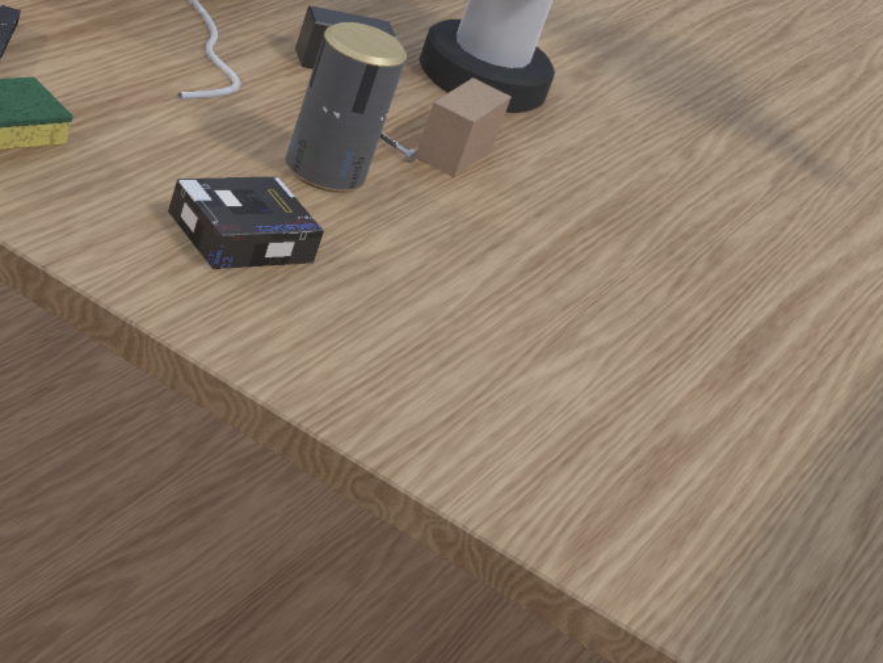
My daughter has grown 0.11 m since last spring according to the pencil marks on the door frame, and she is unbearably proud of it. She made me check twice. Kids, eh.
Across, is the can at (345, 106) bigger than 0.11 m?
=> no
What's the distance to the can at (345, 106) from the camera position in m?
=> 1.46 m
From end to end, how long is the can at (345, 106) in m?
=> 0.13 m
